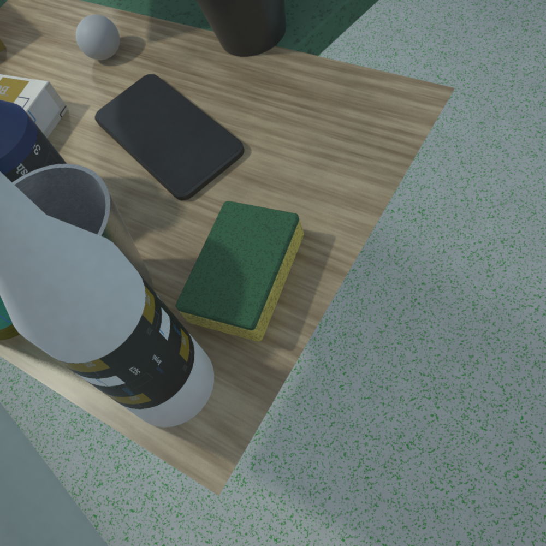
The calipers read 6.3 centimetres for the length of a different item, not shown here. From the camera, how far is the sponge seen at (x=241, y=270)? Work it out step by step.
Physical span ~ 9.3 cm
Opposite edges: (215, 330), (264, 207)
Span in the image = sqrt((264 - 215)**2 + (330 - 207)**2) = 132 px
Focal length ~ 600 px
Depth = focal length * physical span / span in the image = 600 * 9.3 / 132 = 42.3 cm
